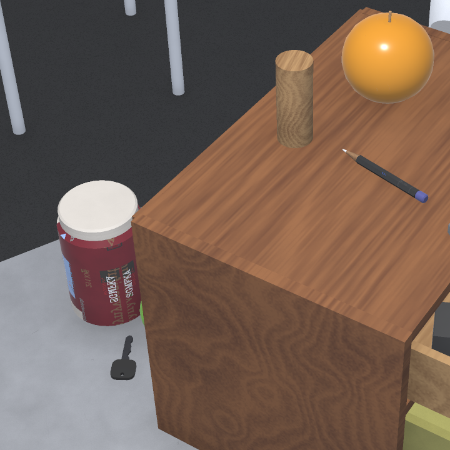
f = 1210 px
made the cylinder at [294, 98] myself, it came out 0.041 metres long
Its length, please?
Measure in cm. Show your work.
Real size = 4.1 cm (as stated)
So the length is 4.1 cm.
